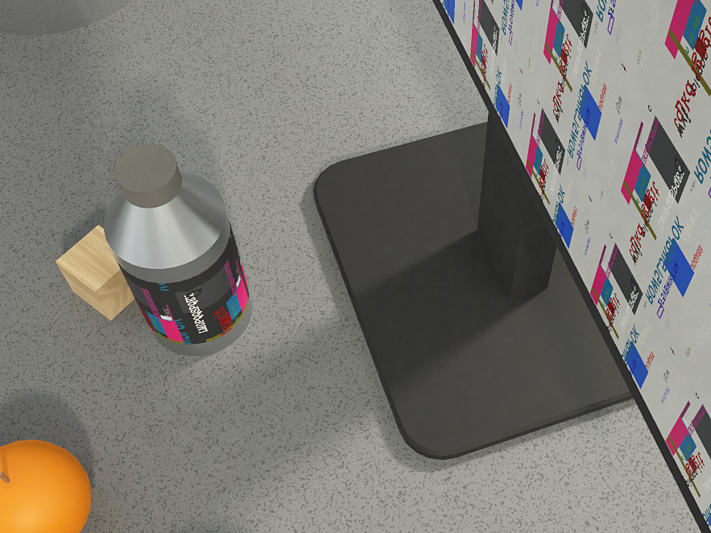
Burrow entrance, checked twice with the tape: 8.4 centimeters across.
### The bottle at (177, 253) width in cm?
6.1 centimeters.

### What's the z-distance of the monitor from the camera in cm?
32 centimeters.

